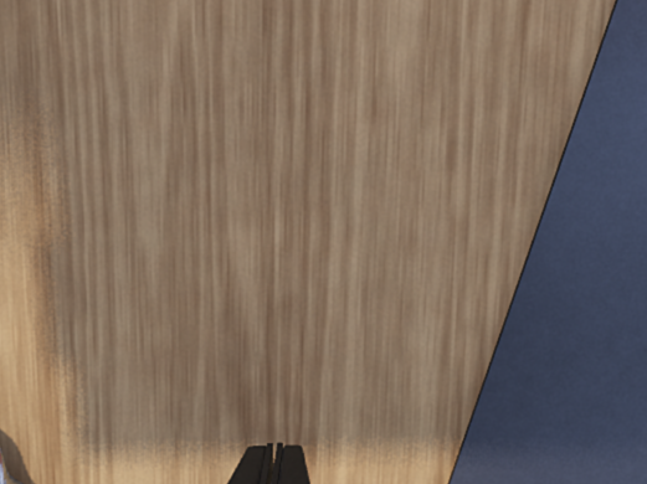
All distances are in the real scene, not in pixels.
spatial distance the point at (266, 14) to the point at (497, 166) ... 50 millimetres
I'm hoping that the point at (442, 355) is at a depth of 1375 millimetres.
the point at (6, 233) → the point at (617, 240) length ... 113 millimetres
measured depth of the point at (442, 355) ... 111 millimetres
